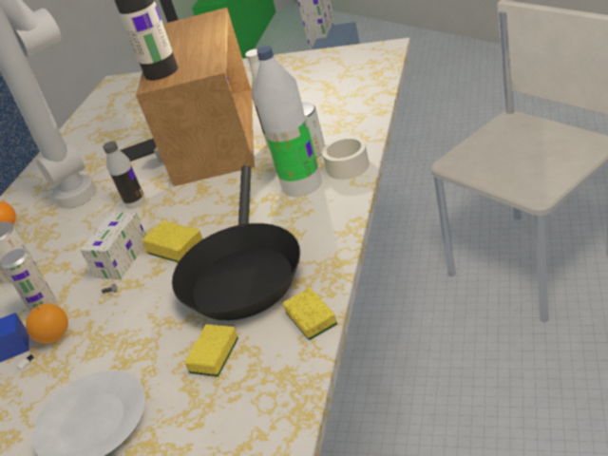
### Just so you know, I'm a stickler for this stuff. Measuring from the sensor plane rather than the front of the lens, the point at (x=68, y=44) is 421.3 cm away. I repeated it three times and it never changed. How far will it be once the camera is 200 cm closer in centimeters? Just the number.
221.3

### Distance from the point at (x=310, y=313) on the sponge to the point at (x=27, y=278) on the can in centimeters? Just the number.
53.8

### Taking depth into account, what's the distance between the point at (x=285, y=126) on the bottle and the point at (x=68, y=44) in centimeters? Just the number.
322.5

